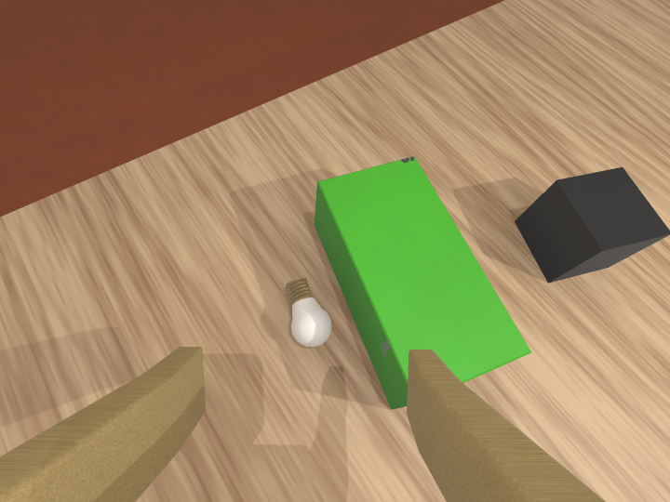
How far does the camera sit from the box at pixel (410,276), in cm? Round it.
19 cm
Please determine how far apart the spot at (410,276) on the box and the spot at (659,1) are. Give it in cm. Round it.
51 cm
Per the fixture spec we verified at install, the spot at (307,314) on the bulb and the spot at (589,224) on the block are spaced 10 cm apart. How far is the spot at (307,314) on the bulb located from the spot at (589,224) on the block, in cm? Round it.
10 cm
